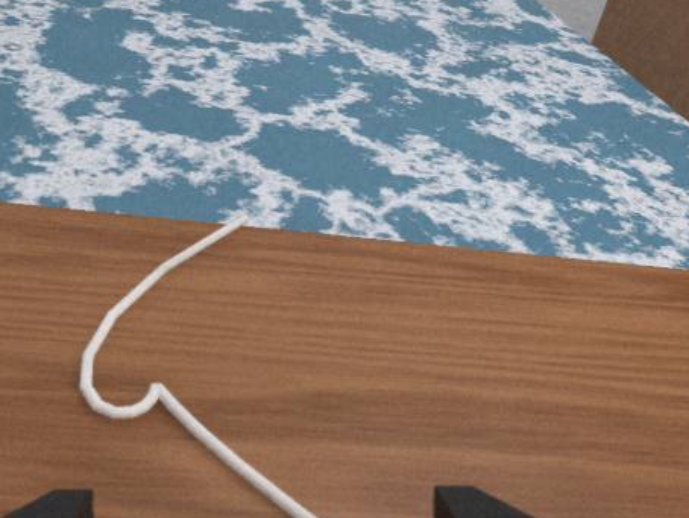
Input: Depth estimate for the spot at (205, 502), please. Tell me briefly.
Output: About 0.222 meters from the camera.
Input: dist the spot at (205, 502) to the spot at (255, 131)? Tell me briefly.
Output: approx 0.232 meters
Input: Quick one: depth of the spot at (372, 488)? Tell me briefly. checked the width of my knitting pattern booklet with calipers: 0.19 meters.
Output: I'd say 0.238 meters.
